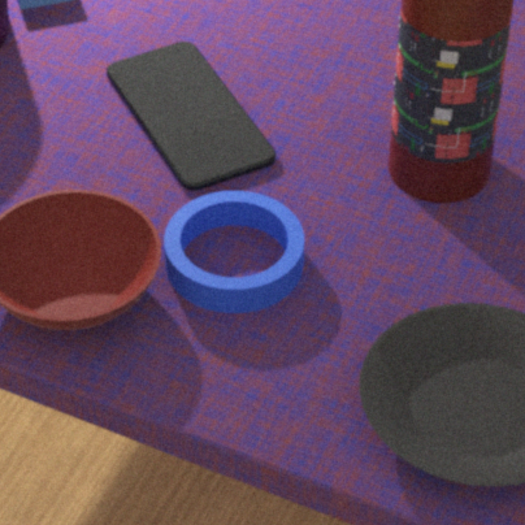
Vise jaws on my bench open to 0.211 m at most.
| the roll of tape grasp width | 0.096 m |
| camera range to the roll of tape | 1.171 m |
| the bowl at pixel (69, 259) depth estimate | 1.223 m |
